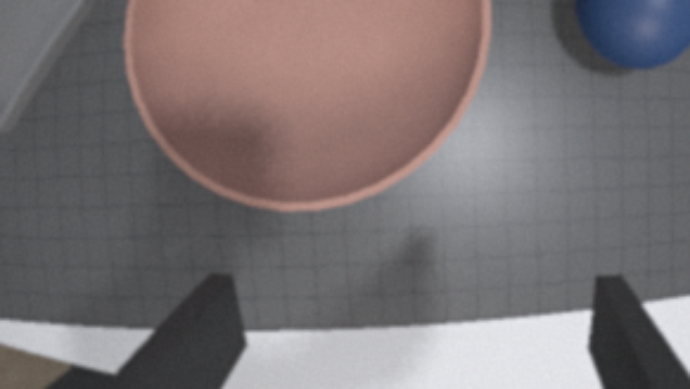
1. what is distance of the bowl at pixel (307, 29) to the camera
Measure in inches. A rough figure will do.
About 9 inches
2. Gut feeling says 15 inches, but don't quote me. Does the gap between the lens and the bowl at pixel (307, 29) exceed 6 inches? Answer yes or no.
Yes
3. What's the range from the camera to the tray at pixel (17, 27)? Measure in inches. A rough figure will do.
About 9 inches
